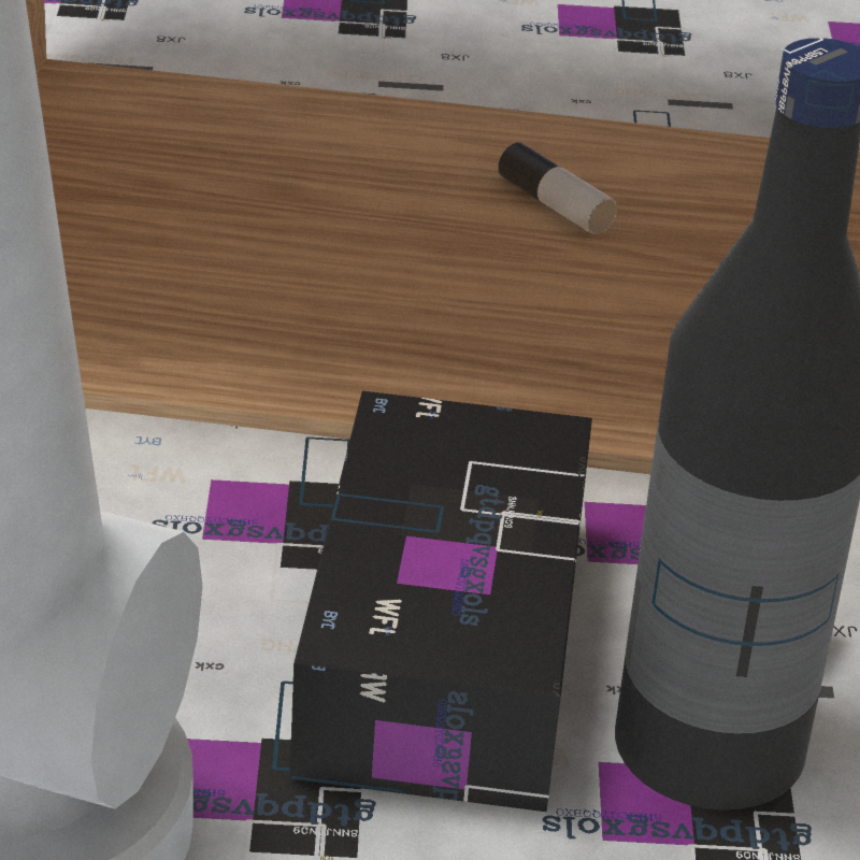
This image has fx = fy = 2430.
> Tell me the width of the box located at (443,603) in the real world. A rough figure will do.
0.1 m
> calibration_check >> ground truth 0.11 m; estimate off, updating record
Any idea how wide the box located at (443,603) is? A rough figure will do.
0.11 m
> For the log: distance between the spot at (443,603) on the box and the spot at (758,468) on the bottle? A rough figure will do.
0.17 m
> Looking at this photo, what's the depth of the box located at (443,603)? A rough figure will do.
1.04 m
